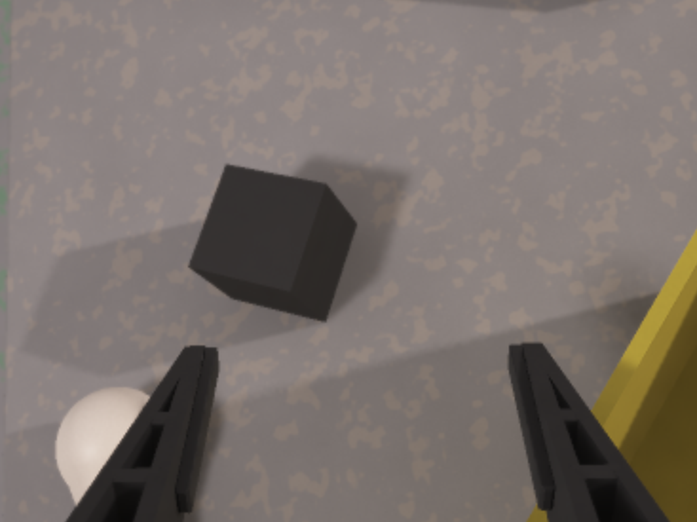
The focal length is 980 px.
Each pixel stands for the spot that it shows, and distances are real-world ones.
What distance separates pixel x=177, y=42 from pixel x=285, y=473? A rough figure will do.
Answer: 6 inches
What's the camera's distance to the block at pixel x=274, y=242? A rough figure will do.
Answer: 10 inches
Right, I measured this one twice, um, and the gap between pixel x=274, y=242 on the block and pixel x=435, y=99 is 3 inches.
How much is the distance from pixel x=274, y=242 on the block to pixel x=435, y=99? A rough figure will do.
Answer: 3 inches
